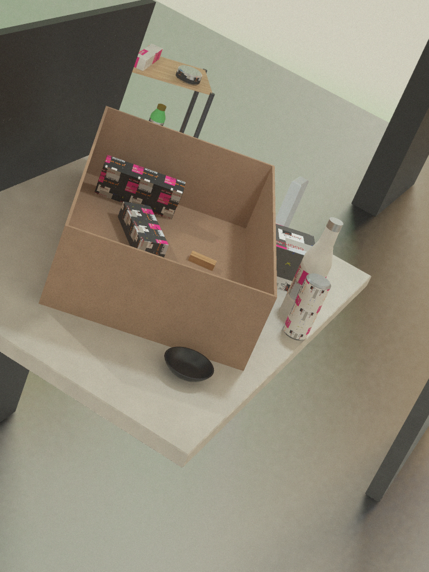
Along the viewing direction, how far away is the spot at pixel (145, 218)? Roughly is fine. 2.4m.
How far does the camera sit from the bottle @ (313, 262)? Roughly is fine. 2.3m.
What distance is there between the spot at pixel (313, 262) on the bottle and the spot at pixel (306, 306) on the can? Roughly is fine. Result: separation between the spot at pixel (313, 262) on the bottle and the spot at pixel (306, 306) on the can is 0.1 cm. It looks closer to 0.1m, so I'd double-check that 0.1 cm.
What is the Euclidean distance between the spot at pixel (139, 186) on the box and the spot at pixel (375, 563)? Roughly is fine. 1.4m.
